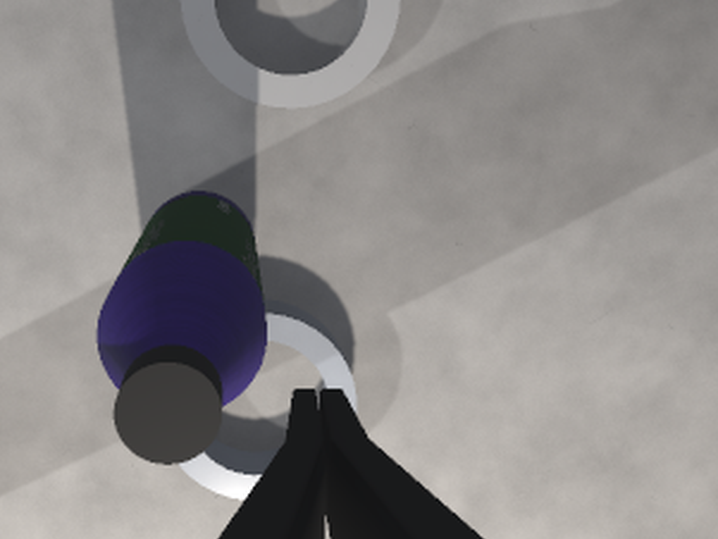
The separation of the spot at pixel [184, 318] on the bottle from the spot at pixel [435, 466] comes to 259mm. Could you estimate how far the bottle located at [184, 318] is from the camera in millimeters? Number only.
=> 224
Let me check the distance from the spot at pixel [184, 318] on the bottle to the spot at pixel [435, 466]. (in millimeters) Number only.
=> 259
